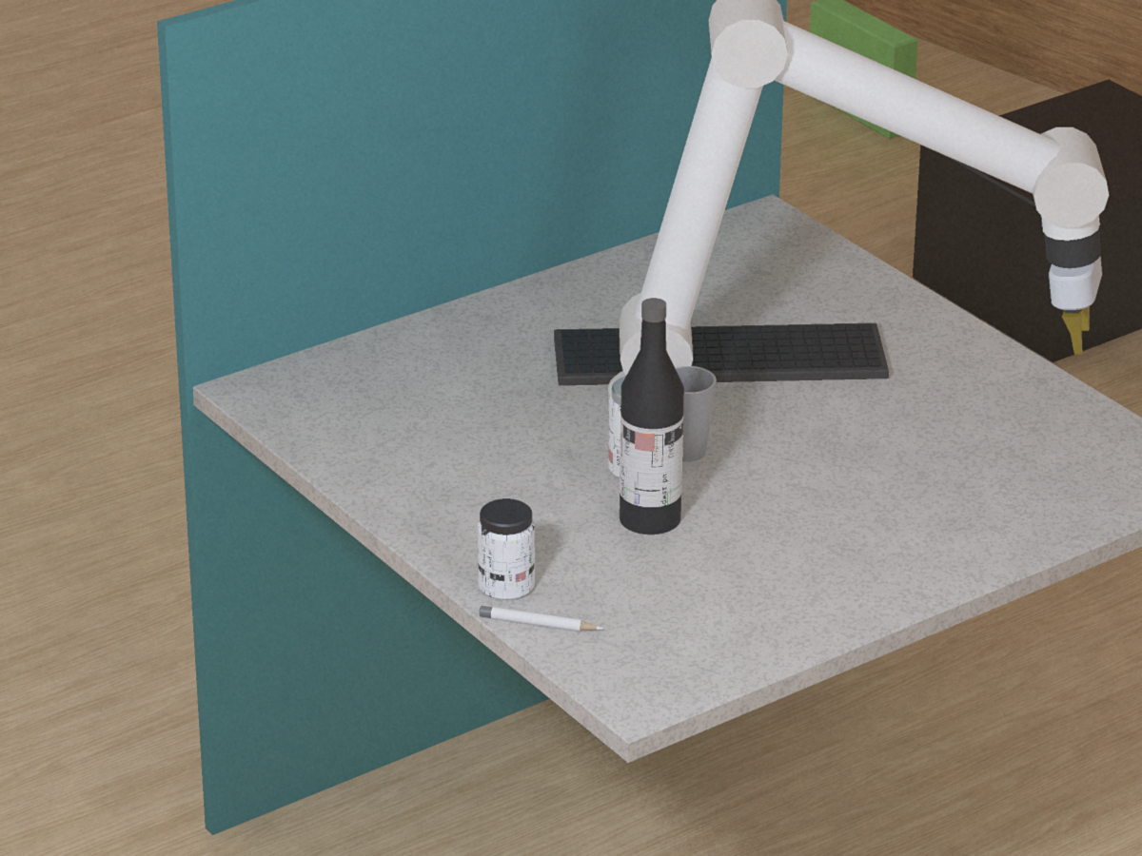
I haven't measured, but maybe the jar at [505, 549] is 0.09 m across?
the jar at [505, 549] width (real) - 0.07 m
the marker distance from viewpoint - 4.17 m
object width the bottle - 0.07 m
